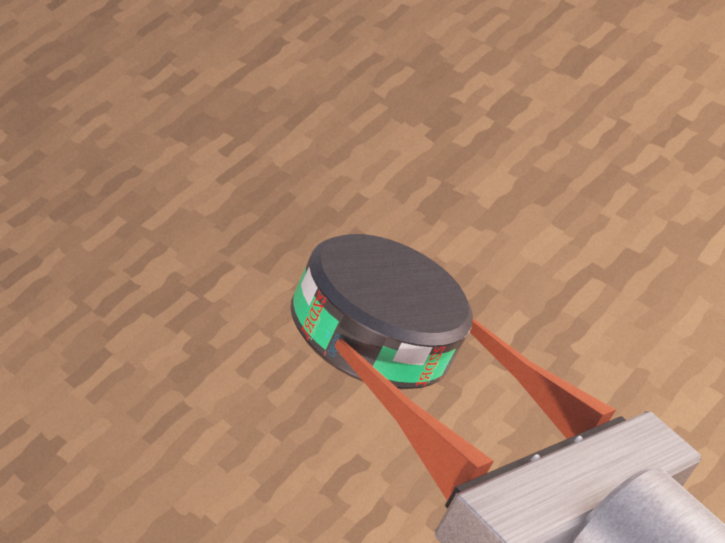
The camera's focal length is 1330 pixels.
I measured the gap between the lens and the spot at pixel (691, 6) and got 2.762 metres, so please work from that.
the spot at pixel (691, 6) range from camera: 2.762 metres
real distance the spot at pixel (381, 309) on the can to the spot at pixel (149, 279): 1.839 metres
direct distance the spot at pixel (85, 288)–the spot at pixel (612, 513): 1.968 metres
